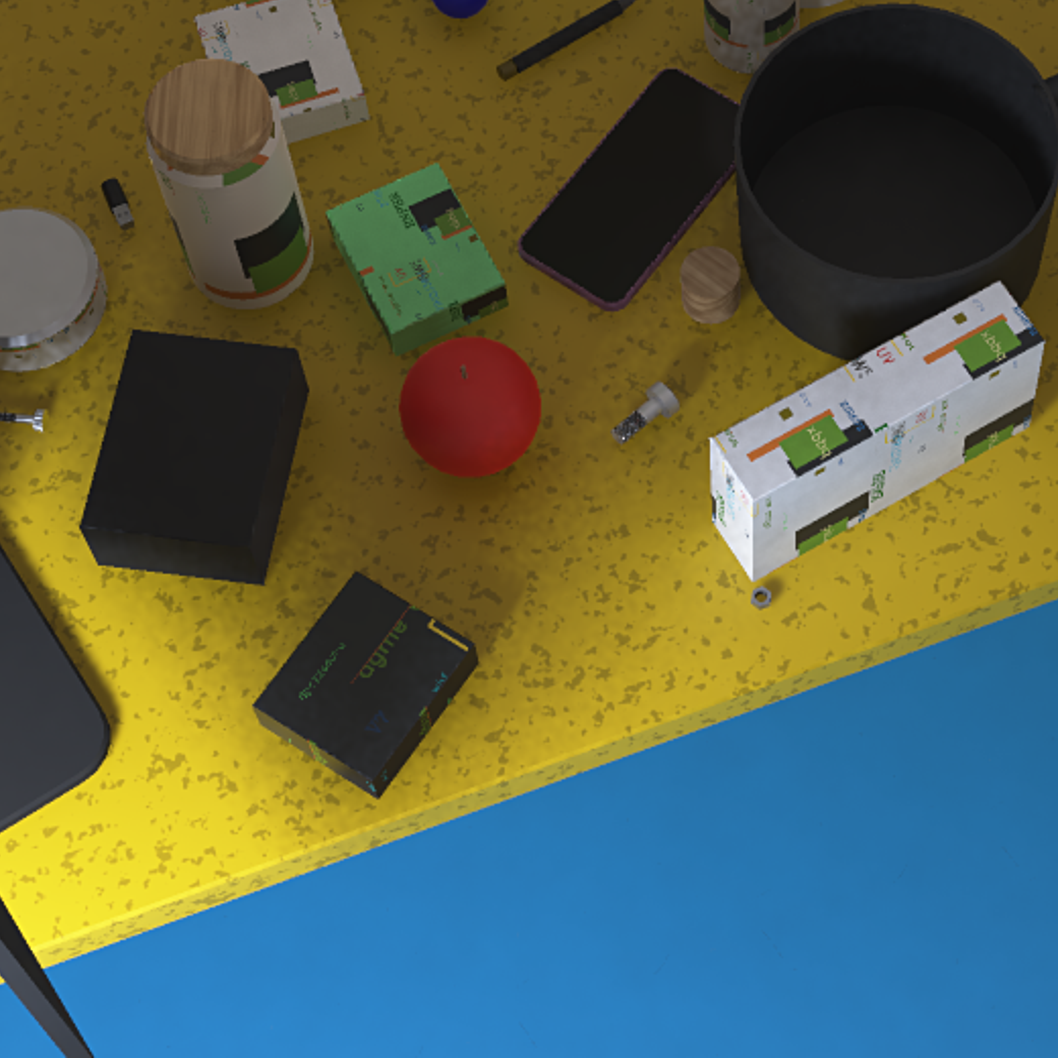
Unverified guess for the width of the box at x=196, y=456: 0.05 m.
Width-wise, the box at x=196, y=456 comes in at 0.09 m.
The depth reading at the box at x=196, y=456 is 1.48 m.
